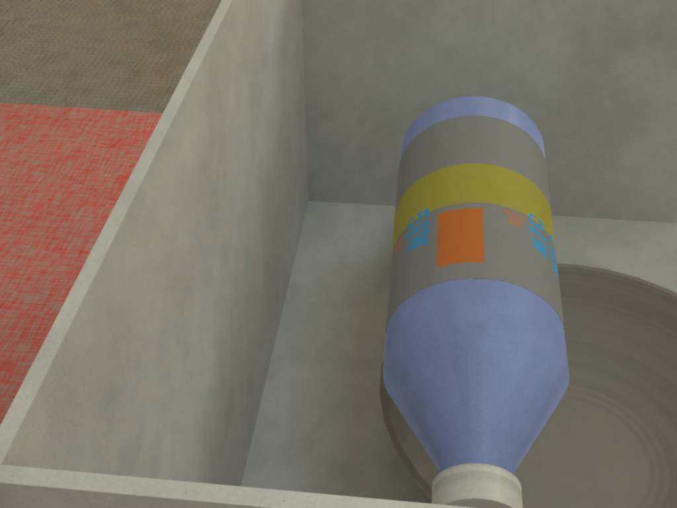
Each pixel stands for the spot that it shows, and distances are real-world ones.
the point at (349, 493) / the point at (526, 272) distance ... 15.7 cm.
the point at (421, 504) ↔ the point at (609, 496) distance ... 28.5 cm.
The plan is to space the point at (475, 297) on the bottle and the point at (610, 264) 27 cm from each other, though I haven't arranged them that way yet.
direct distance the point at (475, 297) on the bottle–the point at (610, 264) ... 26.9 cm.
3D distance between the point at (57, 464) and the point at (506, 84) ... 40.6 cm.
